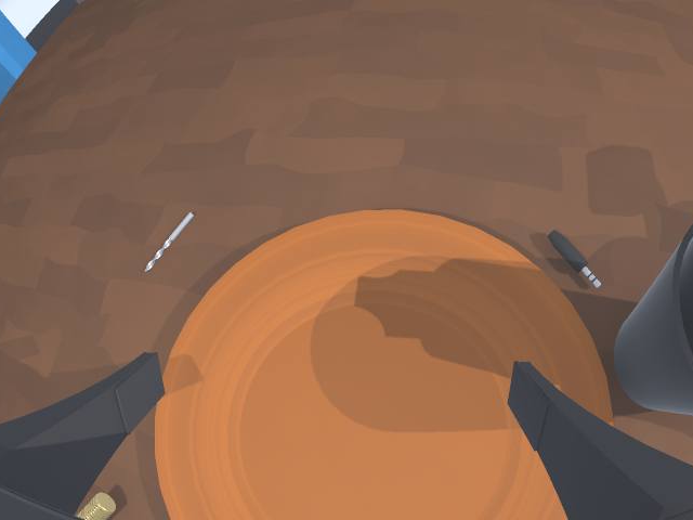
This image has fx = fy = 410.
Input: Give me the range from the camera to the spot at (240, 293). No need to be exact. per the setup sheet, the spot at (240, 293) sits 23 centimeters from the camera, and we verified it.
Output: 23 centimeters.
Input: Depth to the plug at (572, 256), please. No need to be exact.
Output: 20 centimeters.
